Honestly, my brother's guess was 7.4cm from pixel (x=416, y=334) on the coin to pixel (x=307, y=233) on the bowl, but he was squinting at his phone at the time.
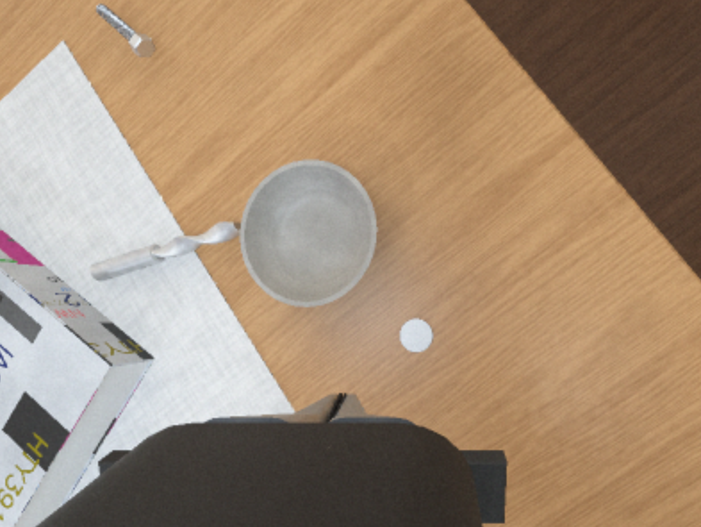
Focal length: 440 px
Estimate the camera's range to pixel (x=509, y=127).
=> 24.3cm
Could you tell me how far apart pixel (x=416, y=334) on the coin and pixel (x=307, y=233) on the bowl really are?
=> 9.2cm
